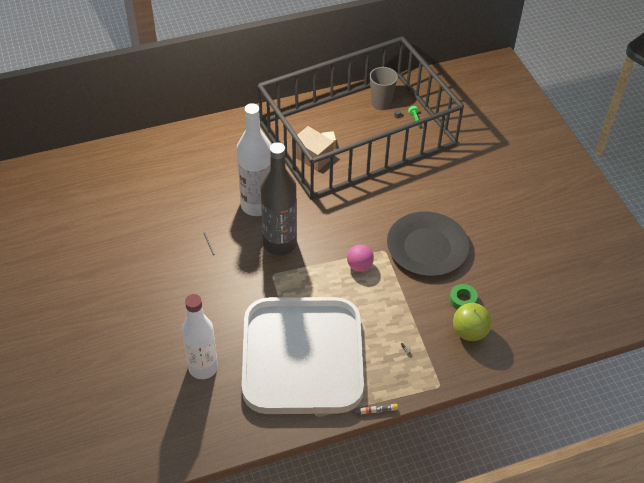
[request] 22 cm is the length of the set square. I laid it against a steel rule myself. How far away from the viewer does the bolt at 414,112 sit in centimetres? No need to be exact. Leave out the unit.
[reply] 242
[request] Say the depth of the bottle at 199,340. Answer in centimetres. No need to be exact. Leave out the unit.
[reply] 183
